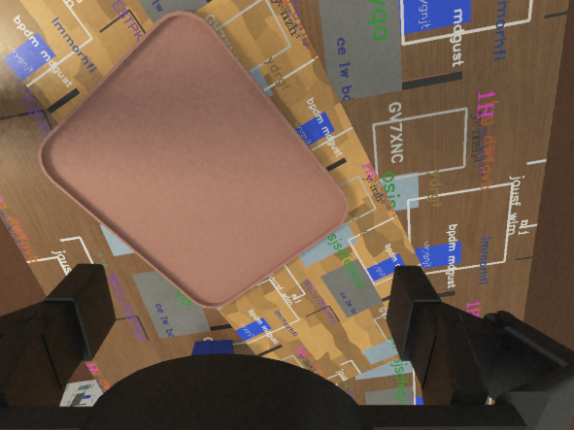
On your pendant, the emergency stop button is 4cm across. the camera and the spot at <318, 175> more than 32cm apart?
yes
